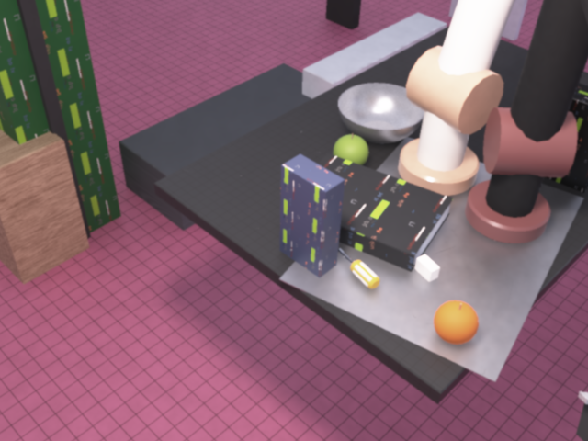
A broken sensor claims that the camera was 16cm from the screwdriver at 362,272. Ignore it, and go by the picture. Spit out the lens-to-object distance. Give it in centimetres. Approx. 101.7cm.
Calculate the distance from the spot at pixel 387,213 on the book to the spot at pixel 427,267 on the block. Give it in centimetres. Approx. 12.2cm.
